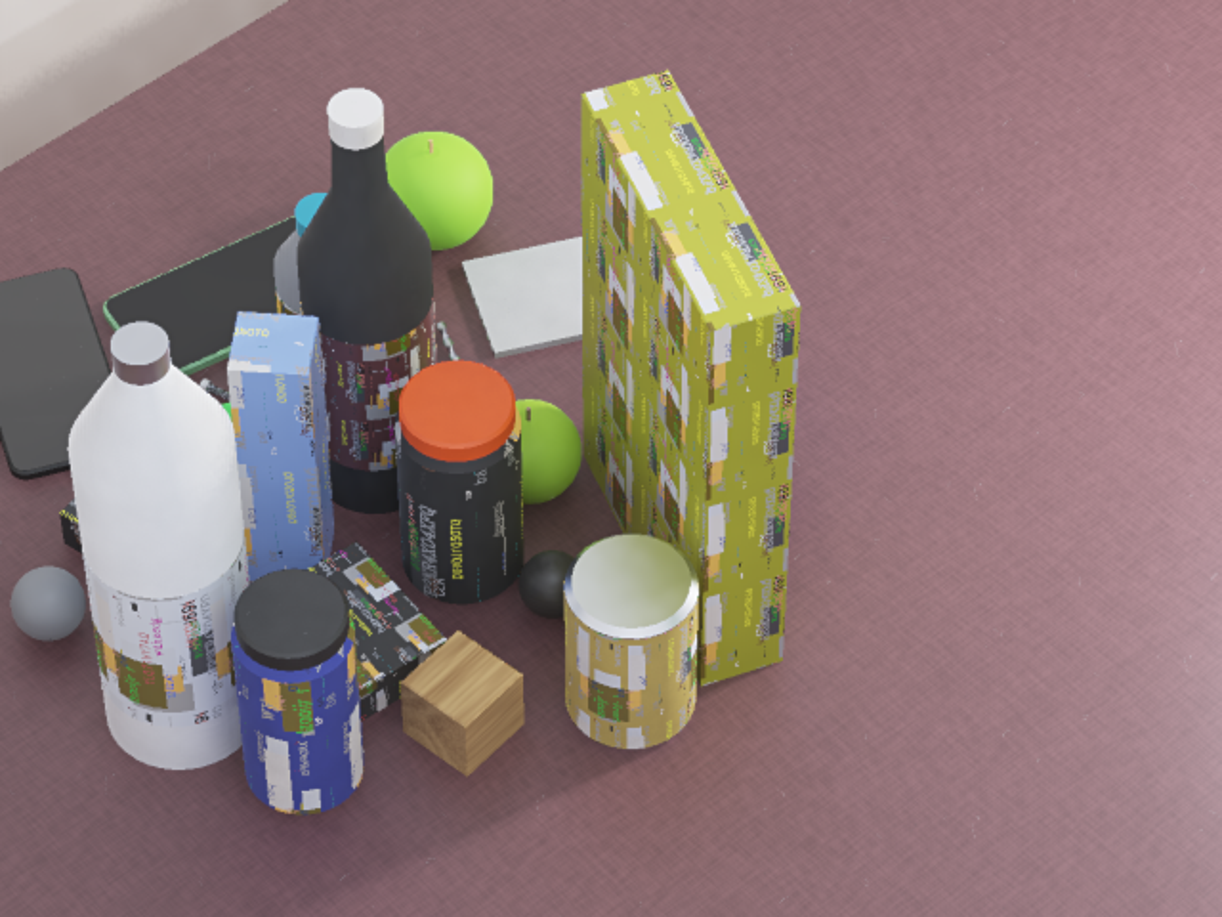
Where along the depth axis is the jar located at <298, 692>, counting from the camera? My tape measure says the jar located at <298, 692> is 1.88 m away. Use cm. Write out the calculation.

Depth = 188.0 cm (as stated)
So the depth is 188.0 cm.
